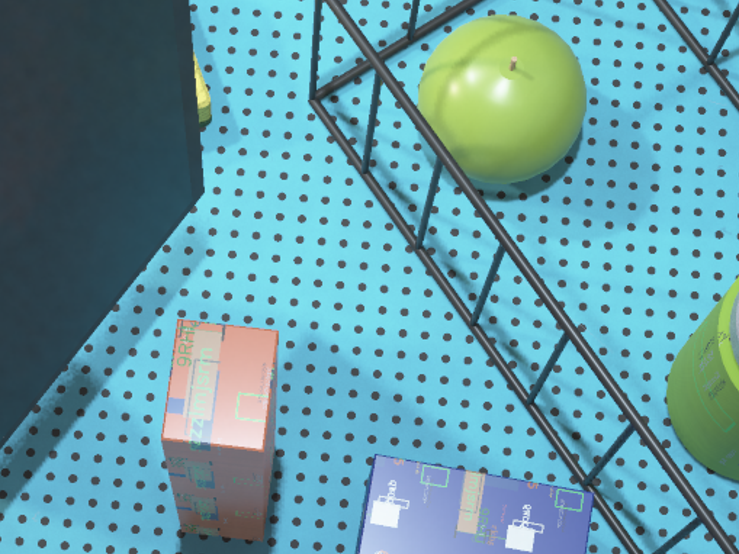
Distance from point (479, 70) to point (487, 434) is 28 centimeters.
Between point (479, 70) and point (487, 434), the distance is 28 centimeters.
